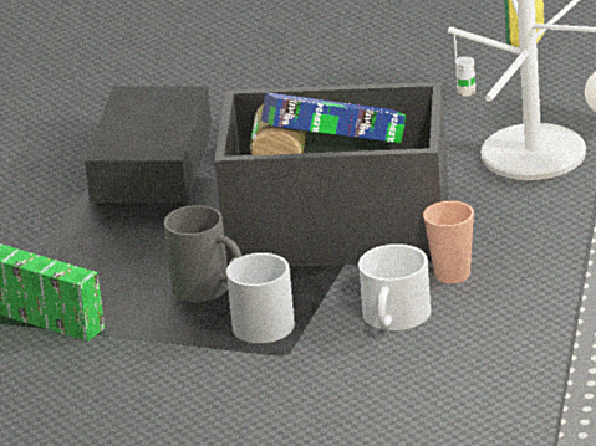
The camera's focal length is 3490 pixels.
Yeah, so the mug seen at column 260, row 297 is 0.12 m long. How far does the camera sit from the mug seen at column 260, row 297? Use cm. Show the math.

True size ≈ 12.0 cm (given)
Edges: (256, 253), (265, 342)
Size in pixels = √((265 − 256)² + (342 − 253)²) = 89 px
Distance = focal length × true size ÷ size in pixels = 3490 × 12.0 ÷ 89 = 470.6 cm
